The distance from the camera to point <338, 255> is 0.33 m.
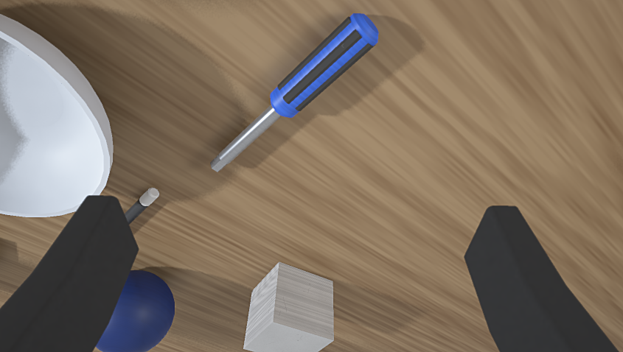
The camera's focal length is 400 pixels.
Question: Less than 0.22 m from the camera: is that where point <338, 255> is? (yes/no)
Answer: No

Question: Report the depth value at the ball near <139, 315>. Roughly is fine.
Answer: 0.31 m

